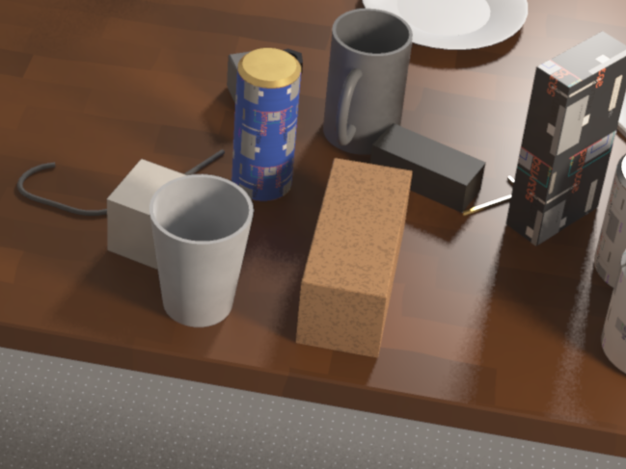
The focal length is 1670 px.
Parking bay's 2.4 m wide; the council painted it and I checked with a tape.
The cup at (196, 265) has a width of 0.07 m.
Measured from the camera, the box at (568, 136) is 1.36 m away.
